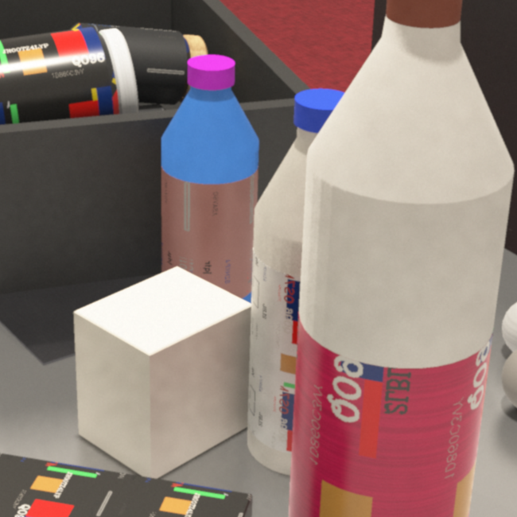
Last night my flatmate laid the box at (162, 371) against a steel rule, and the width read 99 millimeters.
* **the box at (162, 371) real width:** 99 millimeters
